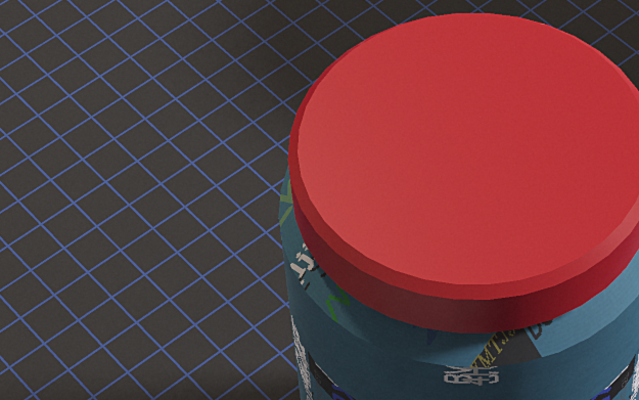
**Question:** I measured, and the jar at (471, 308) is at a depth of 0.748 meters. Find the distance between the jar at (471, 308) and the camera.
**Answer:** That's 0.748 meters.

